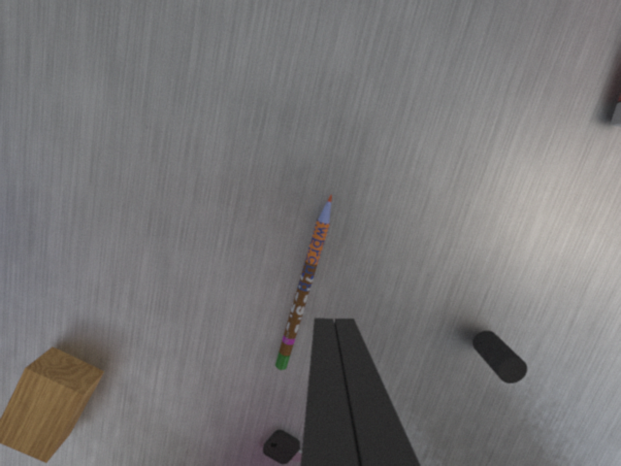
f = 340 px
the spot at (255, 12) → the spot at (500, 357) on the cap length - 20.7 cm.
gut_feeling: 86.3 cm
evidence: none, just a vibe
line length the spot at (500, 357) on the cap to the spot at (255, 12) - 20.7 cm.
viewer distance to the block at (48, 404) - 18 cm.
